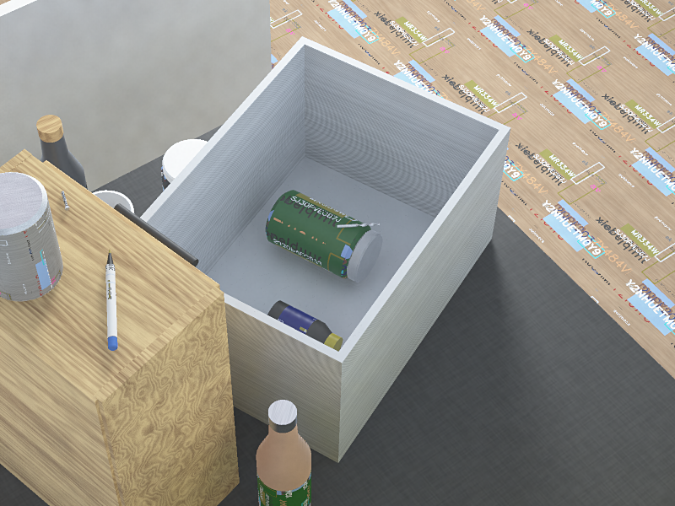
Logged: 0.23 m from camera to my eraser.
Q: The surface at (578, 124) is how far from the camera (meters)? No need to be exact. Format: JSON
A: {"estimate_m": 3.1}
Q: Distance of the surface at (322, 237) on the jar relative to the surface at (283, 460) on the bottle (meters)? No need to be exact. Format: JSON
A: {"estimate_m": 0.4}
